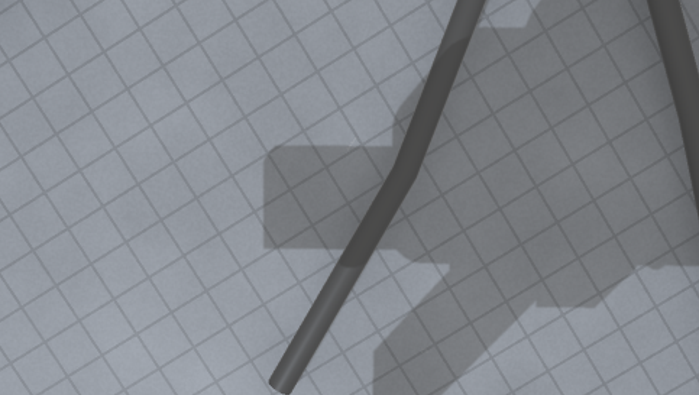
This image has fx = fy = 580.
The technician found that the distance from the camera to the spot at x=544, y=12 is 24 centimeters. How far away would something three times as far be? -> 72 centimeters
